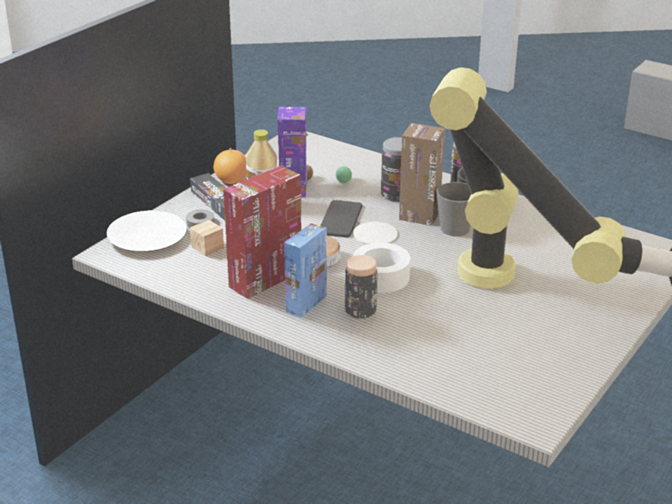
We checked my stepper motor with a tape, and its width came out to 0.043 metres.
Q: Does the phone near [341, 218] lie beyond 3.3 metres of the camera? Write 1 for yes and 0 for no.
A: 0
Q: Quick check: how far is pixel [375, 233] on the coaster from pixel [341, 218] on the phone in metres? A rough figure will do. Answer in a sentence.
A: The straight-line distance between pixel [375, 233] on the coaster and pixel [341, 218] on the phone is 0.1 metres.
